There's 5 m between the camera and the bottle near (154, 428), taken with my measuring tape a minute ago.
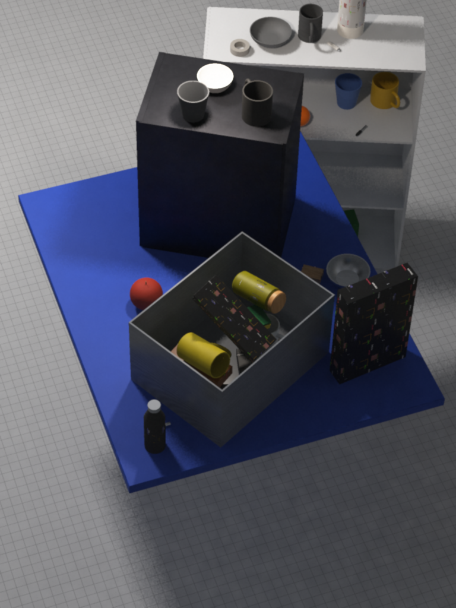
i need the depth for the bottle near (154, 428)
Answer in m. 5 m
